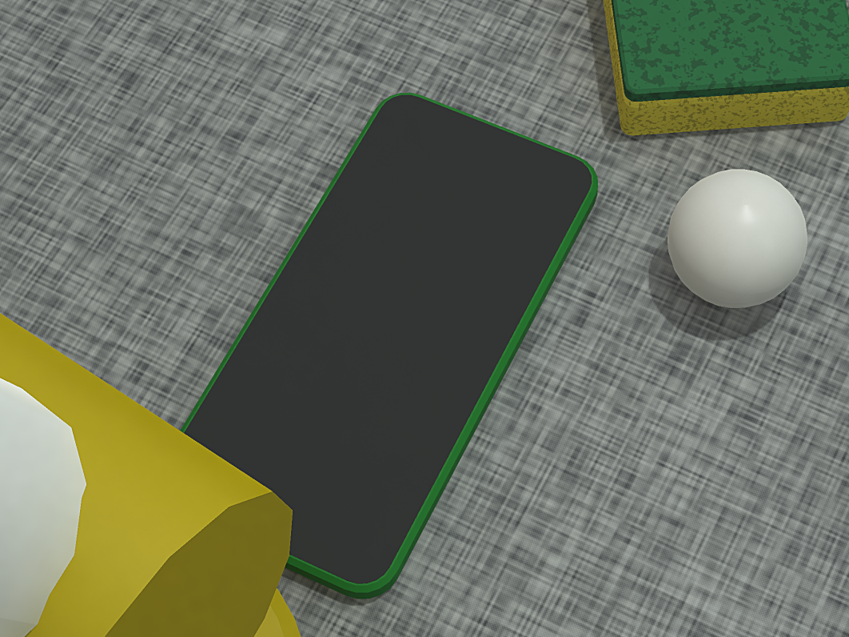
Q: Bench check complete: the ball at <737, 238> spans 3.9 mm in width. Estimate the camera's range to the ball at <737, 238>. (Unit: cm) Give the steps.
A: 3.9 mm can't be right, so I'll go by the picture.
True size: about 3.9 cm
Edge pixels: (667, 238), (807, 238)
Size in the image = 807 - 667 = 140 px
Focal length: about 1820 px
Depth = focal length * true size / size in the image = 1820 * 3.9 / 140 = 50.7 cm
